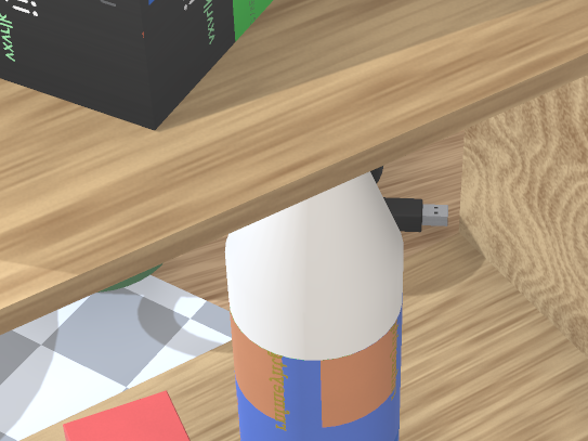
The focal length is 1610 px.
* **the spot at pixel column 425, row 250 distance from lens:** 73.4 centimetres
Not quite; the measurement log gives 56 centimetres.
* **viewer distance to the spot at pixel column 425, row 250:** 56 centimetres
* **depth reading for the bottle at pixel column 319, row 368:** 41 centimetres
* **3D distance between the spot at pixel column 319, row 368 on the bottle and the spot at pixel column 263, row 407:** 2.7 centimetres
